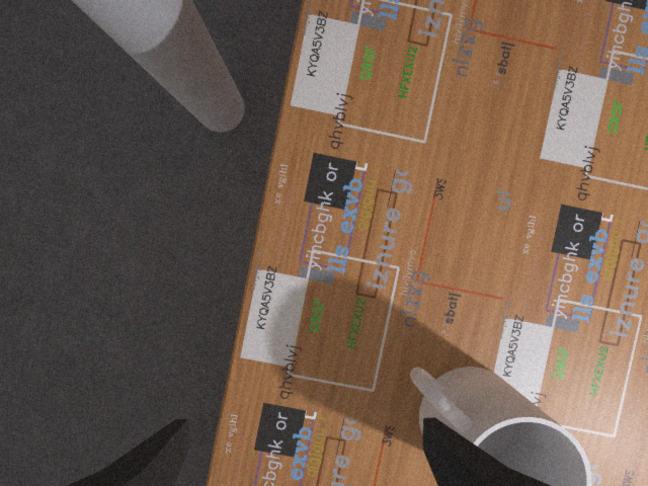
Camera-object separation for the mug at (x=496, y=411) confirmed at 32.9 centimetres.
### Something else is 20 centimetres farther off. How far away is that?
52.9 centimetres

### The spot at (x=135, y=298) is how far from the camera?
Around 101 centimetres

